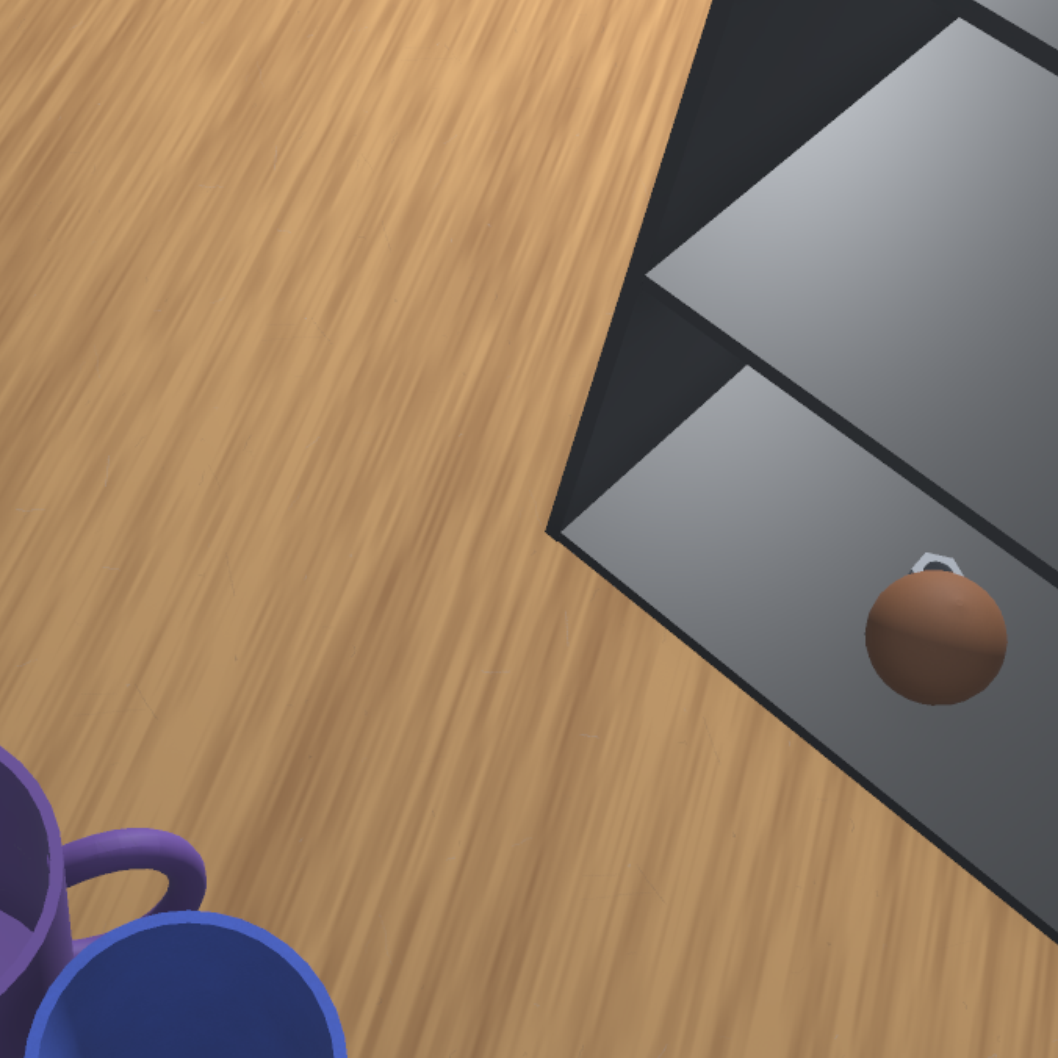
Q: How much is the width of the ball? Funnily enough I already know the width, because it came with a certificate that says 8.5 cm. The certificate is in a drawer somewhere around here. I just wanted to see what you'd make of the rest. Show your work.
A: Actual size = 8.5 cm (given)
There's nothing to calculate: the width is 8.5 cm.
